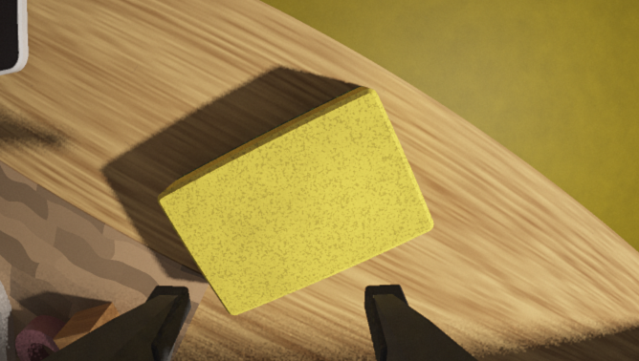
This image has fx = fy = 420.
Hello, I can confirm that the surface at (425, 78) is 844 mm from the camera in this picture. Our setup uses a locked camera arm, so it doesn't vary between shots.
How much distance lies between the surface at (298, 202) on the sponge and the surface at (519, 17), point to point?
Around 873 mm.

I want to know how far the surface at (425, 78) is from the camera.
844 mm.

